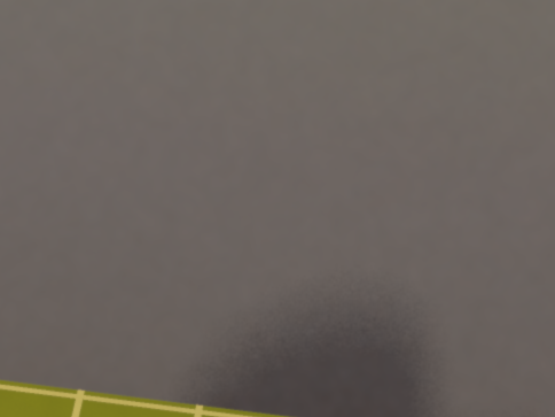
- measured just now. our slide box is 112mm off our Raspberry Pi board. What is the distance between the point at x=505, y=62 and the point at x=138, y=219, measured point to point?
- 182mm
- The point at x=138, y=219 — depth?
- 1172mm
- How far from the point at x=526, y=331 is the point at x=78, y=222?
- 208mm
